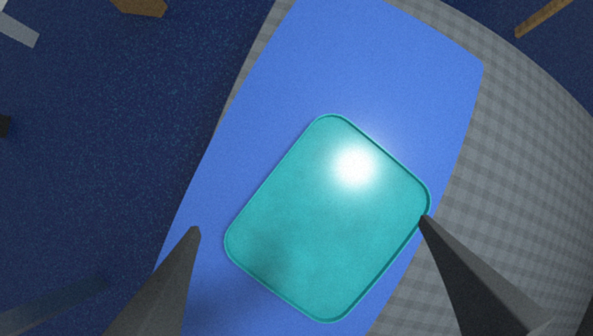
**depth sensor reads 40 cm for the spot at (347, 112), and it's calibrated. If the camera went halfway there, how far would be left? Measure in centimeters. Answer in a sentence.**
That would be 20 cm.

